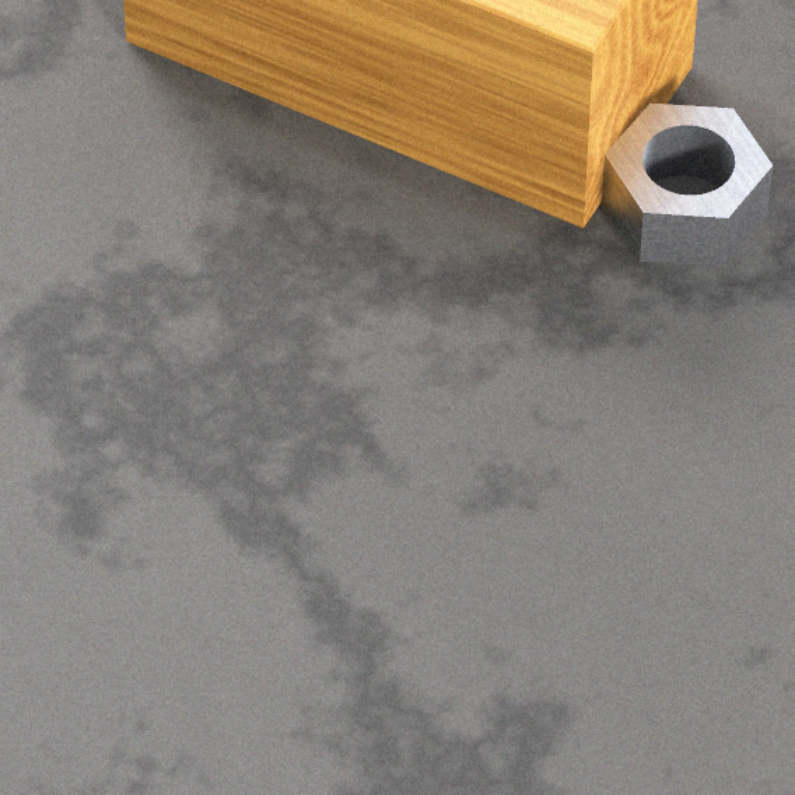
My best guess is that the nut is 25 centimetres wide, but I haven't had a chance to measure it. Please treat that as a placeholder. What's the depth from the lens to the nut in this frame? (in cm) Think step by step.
Physical span ≈ 2.9 cm
Opposite edges: (604, 179), (769, 190)
Span in pixels = √((769 − 604)² + (190 − 179)²) = 165 px
Focal length ≈ 4330 px
Depth = focal length × physical span ÷ span in pixels = 4330 × 2.9 ÷ 165 = 76.1 cm
